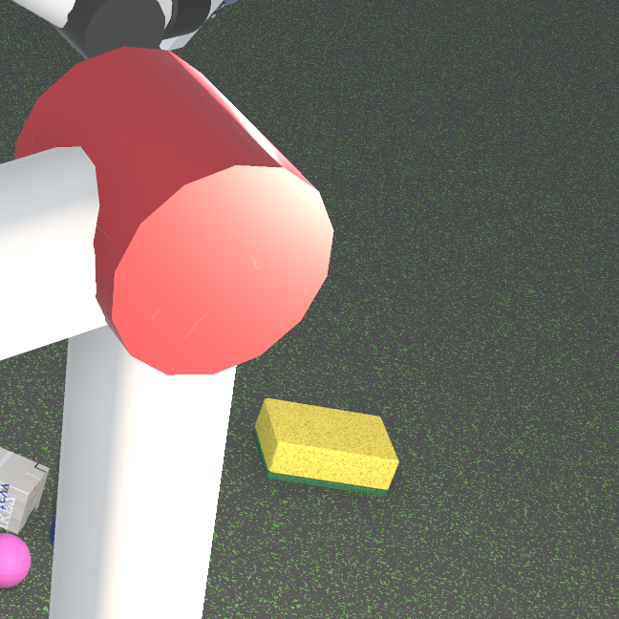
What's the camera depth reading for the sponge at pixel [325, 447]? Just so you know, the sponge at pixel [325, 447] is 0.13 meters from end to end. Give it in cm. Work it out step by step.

Real size = 13.0 cm (given)
Opposite edges: (254, 436), (397, 459)
Size in the image = sqrt((397 - 254)^2 + (459 - 436)^2) = 145 px
Focal length: about 1810 px
Distance from the camera = focal length * real size / size in the image = 1810 * 13.0 / 145 = 162.3 cm
